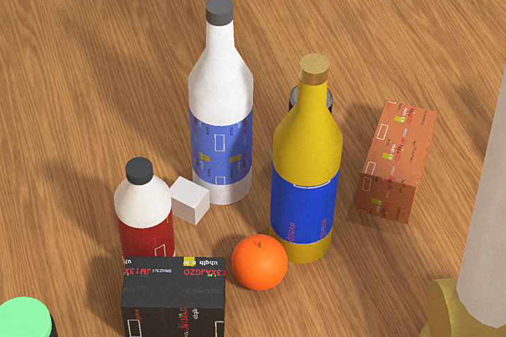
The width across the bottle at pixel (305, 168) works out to 7.3 cm.
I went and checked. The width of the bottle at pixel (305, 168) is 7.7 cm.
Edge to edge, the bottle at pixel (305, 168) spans 7.7 cm.
